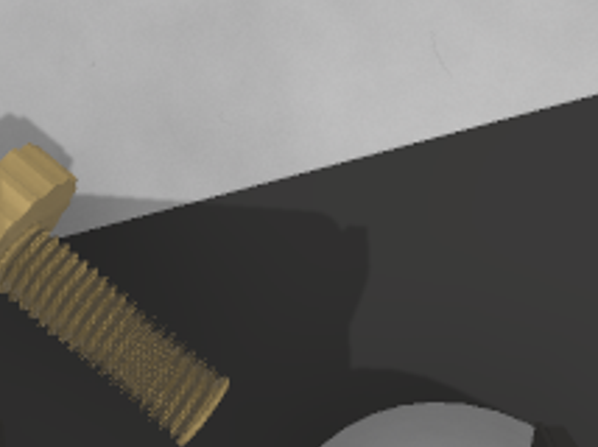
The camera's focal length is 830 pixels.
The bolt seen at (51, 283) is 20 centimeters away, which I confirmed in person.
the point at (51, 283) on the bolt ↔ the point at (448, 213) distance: 10 centimeters.
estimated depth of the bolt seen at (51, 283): 20 centimeters.
